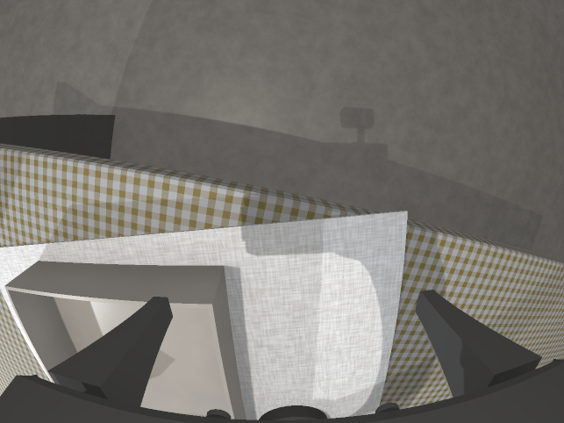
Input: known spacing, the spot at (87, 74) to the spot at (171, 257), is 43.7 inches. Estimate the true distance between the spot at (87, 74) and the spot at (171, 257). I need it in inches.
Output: 43.7 inches
